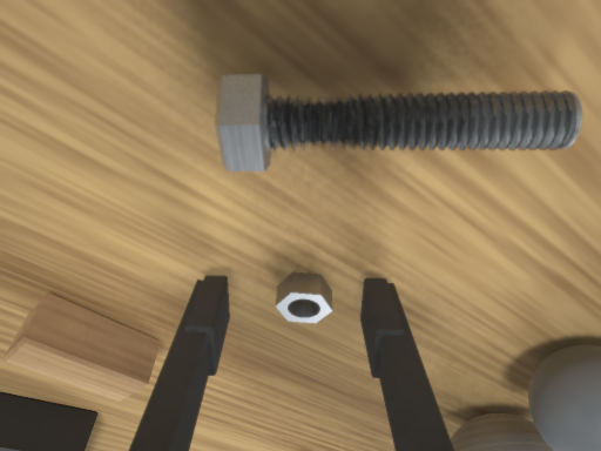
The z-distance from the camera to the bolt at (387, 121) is 8.7 cm.
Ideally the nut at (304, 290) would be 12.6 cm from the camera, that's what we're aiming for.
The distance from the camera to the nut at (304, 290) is 13.6 cm.
